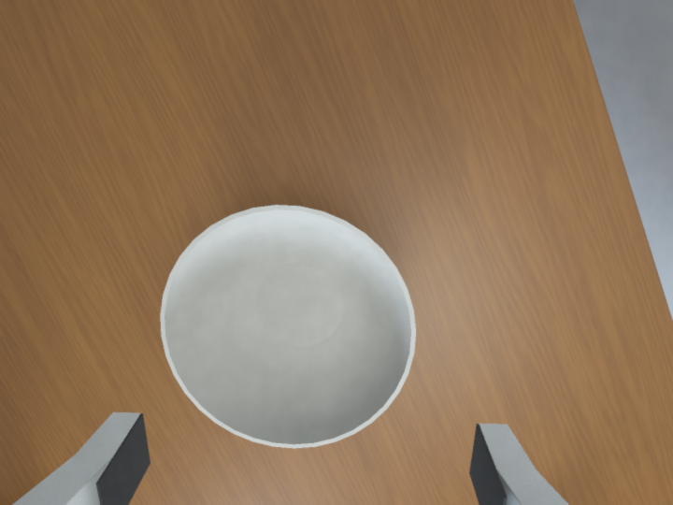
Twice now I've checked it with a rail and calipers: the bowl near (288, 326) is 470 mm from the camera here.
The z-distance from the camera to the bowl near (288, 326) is 470 mm.
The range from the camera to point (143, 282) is 477 mm.
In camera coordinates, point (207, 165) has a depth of 446 mm.
